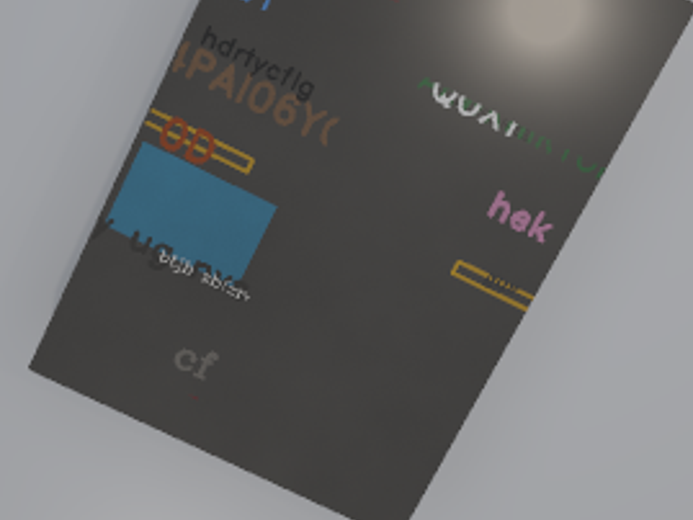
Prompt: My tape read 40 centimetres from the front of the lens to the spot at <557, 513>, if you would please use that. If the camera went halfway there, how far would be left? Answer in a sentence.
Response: That would be 20 centimetres.

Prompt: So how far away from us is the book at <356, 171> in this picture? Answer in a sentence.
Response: The depth of the book at <356, 171> is 34.4 centimetres.

